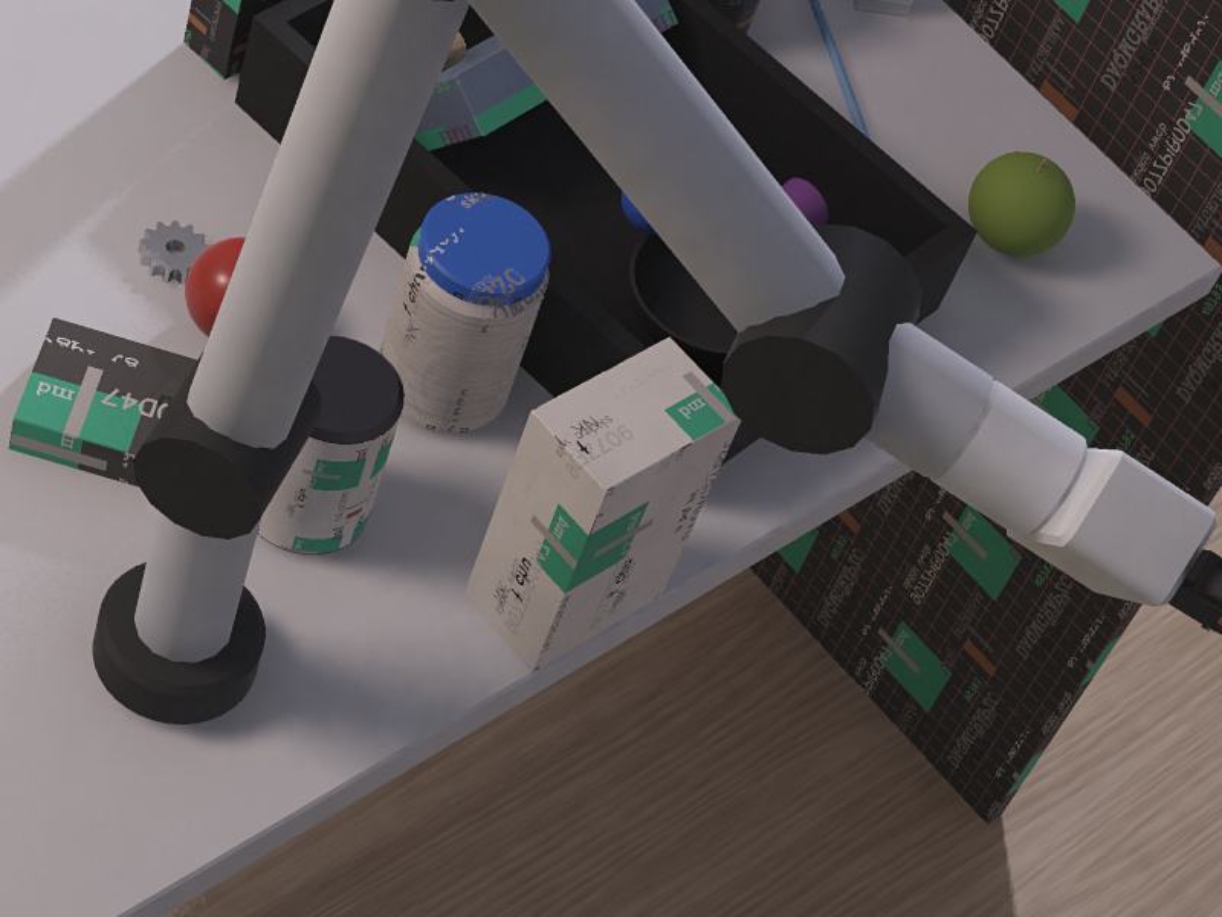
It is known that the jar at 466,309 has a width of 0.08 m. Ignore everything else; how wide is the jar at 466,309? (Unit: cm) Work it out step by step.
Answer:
Actual size = 8.0 cm (from the question)
No estimate is needed, so the answer is 8.0 cm.
